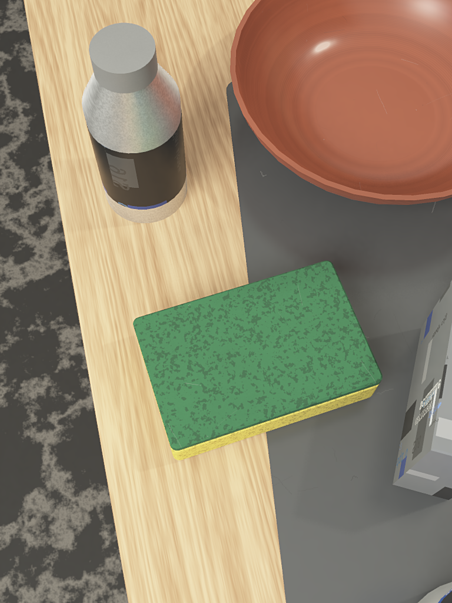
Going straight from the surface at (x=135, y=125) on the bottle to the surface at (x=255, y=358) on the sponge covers 12.6 centimetres.
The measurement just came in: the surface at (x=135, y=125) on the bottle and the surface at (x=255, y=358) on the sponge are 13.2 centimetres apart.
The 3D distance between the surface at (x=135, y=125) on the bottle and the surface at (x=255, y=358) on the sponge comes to 13.2 centimetres.
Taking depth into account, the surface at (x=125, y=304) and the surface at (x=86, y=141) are 11.9 centimetres apart.
